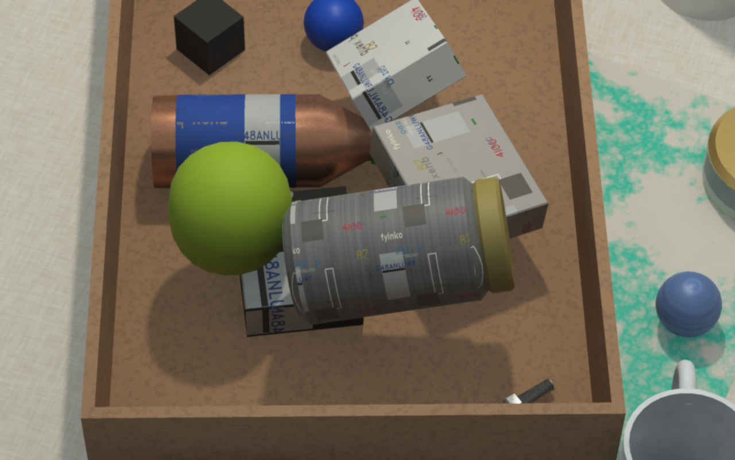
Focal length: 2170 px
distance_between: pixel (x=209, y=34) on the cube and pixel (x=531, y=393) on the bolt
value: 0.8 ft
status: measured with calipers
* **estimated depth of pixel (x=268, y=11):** 3.6 ft
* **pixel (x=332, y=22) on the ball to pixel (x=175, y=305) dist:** 0.5 ft
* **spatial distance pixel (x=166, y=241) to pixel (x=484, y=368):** 0.5 ft
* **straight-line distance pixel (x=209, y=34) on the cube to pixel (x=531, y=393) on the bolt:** 0.8 ft
